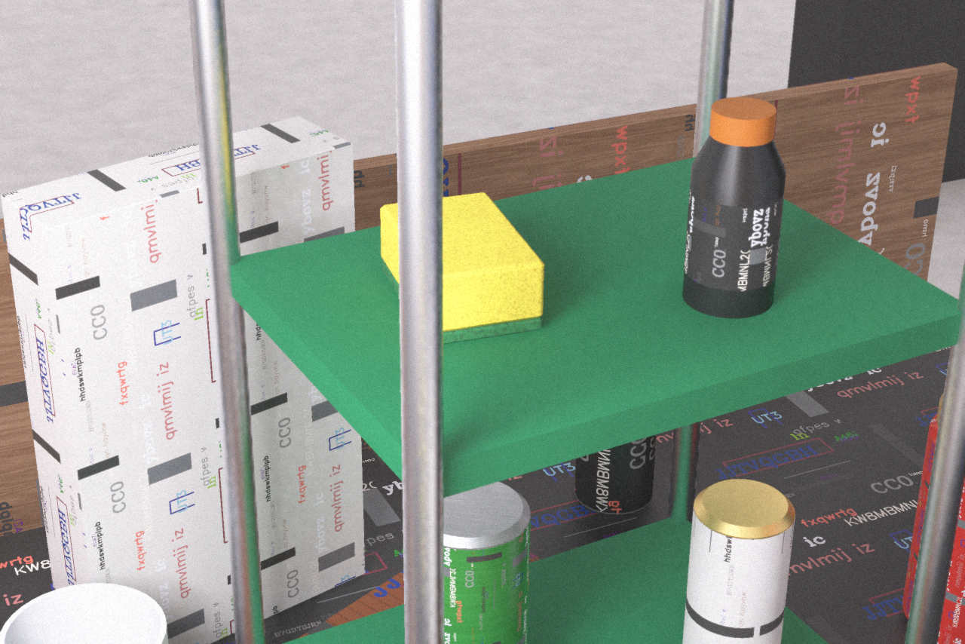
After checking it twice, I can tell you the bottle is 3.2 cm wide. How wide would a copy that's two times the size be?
That comes to 6.4 cm.
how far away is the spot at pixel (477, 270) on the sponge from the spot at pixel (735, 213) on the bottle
Measured point to point, the spot at pixel (735, 213) on the bottle and the spot at pixel (477, 270) on the sponge are 9 cm apart.
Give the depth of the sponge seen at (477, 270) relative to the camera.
The camera depth at the sponge seen at (477, 270) is 57.6 cm.
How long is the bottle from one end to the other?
The true length of the bottle, not its pixel size, is 7.7 cm.
